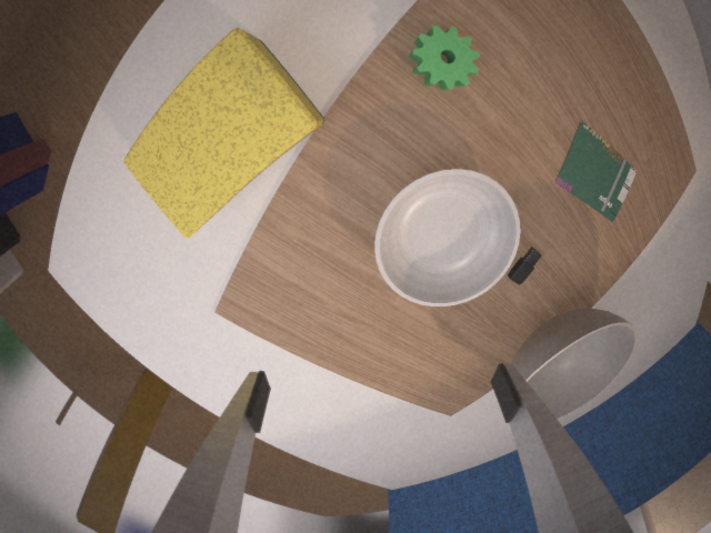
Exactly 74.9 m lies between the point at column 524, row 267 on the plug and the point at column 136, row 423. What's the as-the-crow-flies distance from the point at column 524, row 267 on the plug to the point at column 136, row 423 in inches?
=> I think there's been a mix-up: it looks like 74.9 in, not 74.9 m.
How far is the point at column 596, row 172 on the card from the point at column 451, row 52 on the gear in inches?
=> 5.8 in.
